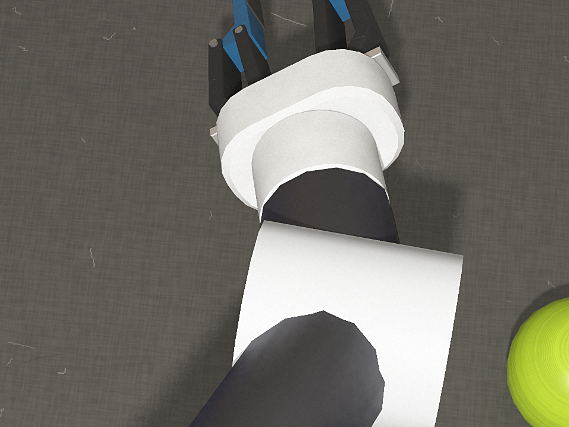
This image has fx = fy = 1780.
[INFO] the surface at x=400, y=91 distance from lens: 41.2 inches
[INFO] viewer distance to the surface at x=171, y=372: 38.7 inches
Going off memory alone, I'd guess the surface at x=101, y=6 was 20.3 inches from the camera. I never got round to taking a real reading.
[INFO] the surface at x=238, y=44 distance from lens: 35.4 inches
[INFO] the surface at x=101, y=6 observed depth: 42.1 inches
